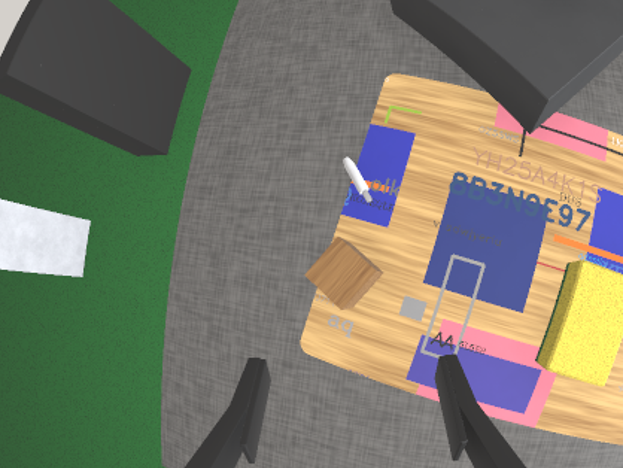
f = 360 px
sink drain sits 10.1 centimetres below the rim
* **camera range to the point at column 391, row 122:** 32.1 centimetres
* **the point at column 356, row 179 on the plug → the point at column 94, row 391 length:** 171.3 centimetres
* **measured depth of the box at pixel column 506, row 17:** 23.1 centimetres
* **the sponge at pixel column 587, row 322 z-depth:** 20.8 centimetres
